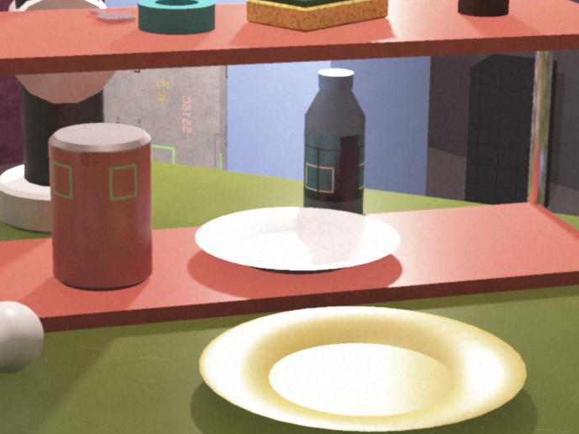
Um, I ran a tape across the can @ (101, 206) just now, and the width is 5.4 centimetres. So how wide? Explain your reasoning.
Actual size = 5.4 cm (your figure)
There's nothing to calculate: the width is 5.4 cm.
